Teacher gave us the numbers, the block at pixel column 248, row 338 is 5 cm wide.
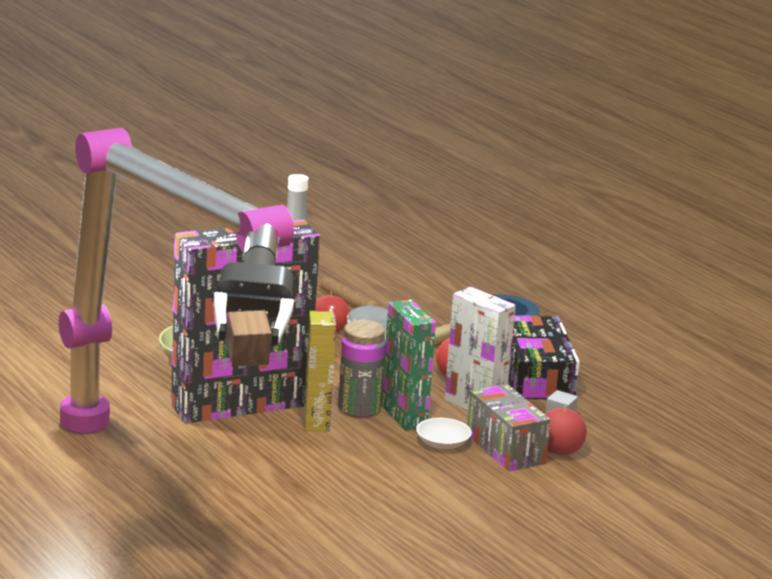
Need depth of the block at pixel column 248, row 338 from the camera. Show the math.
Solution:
Physical size = 5.0 cm (your figure)
Edge pixels: (226, 338), (270, 338)
Size in pixels = 270 − 226 = 44 px
Focal length ≈ 2060 px
Depth = focal length × physical size / size in pixels = 2060 × 5.0 / 44 = 234.1 cm
